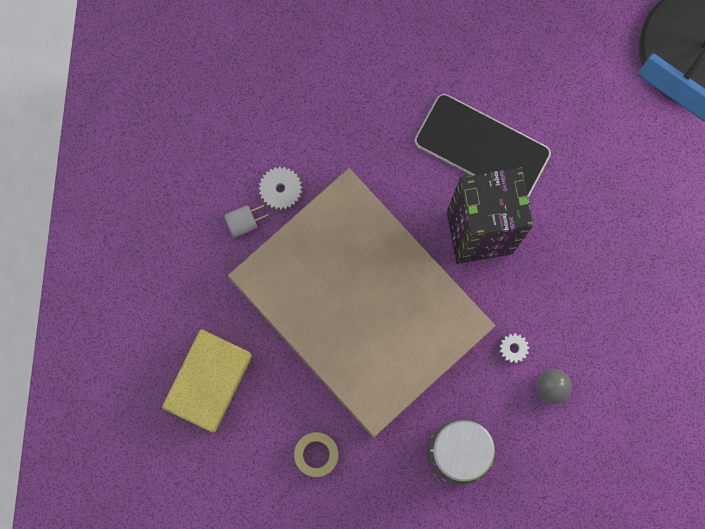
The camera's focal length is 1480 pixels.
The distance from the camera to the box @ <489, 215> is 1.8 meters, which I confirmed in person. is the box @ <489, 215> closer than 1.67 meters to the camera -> no
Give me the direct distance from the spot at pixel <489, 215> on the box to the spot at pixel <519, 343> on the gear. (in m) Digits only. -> 0.25
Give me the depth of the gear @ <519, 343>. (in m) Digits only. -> 1.98
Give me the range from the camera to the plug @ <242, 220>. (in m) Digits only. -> 1.99
